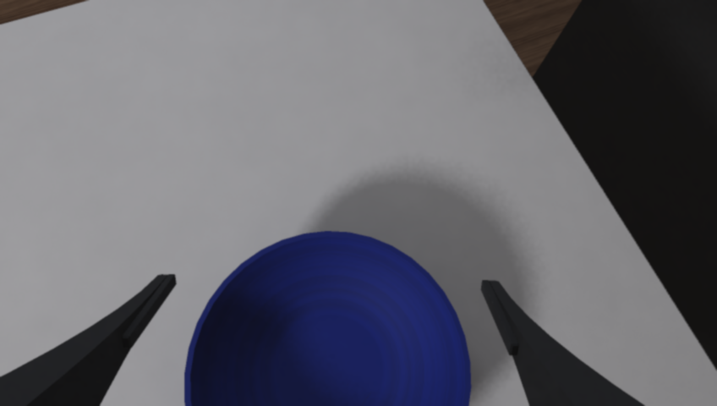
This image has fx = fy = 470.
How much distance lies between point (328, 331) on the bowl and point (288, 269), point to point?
1.7 inches
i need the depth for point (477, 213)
12.2 inches
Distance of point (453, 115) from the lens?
13.2 inches
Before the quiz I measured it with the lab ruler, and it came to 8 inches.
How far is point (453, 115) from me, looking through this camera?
8 inches
